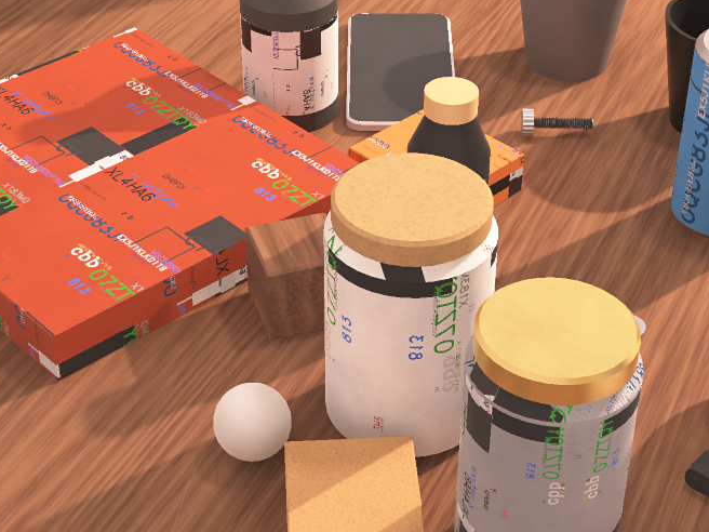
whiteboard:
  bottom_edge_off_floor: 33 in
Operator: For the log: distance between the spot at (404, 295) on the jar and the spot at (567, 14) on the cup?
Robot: 15.9 in
